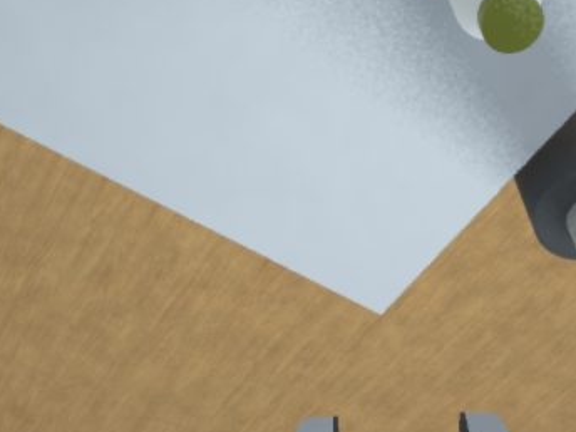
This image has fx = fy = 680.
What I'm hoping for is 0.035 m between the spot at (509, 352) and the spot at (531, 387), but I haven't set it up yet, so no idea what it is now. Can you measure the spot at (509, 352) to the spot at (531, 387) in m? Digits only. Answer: 0.148
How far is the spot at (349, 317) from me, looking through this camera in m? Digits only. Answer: 1.585
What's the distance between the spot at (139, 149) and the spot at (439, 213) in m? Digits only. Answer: 0.235
